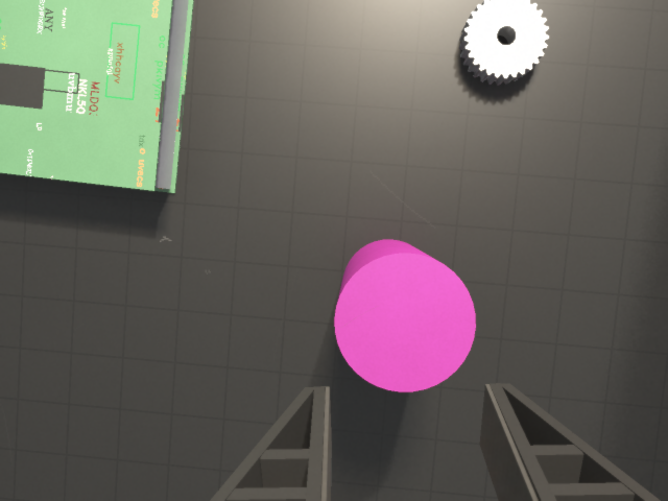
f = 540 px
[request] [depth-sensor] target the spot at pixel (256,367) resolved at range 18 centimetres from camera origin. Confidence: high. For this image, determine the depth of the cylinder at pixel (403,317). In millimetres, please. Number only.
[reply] 115
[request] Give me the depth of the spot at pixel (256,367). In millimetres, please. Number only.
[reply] 180
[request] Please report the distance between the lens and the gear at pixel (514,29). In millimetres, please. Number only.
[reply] 161
